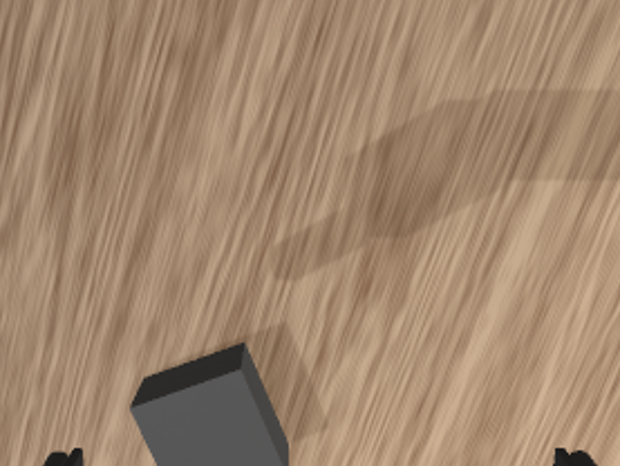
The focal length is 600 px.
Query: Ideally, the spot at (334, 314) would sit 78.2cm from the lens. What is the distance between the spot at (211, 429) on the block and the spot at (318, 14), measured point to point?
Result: The distance is about 11.6cm.
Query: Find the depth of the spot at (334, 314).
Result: Looks like 17.7cm.
